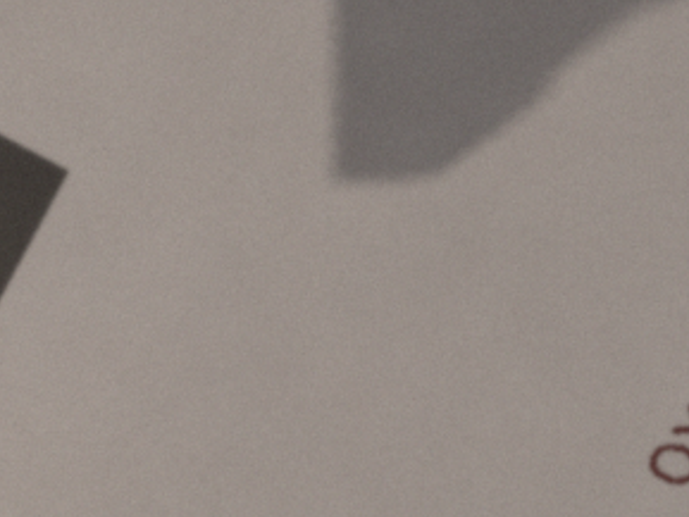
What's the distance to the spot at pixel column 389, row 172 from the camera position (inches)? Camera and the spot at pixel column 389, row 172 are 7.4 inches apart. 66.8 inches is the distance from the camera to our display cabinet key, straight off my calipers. 7.4 inches
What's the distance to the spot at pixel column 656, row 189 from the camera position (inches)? 7.5 inches
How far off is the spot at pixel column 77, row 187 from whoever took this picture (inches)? 7.3 inches
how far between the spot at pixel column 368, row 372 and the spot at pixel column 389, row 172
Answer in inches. 1.1 inches
